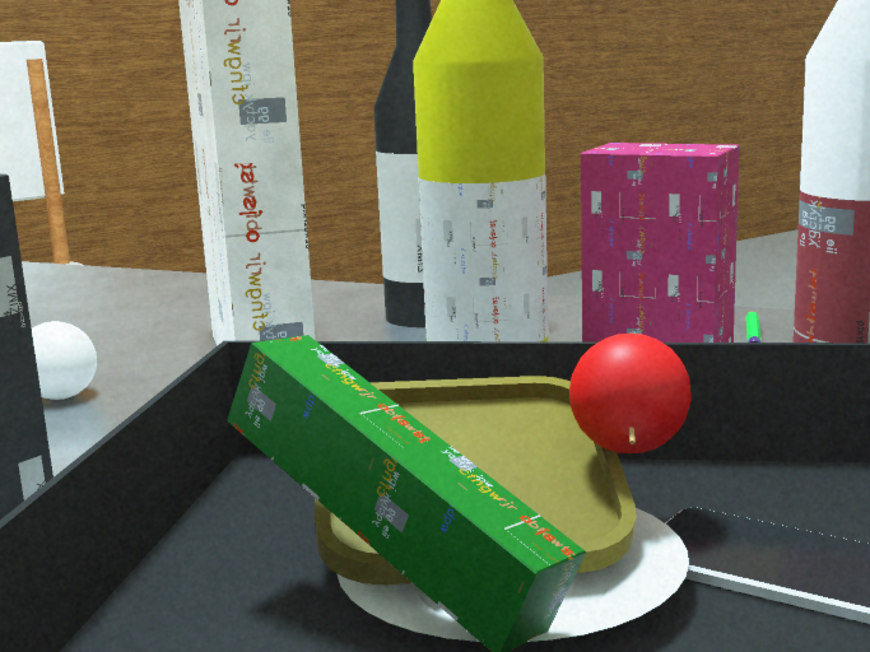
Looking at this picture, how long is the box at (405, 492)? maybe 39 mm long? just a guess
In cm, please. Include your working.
Depth ~ 52.0 cm
Edges: (244, 371), (555, 614)
Apparent size = sqrt((555 - 244)**2 + (614 - 371)**2) = 395 px
Focal length ~ 1210 px
Physical size = depth * apparent size / focal length = 52.0 * 395 / 1210 = 17.0 cm
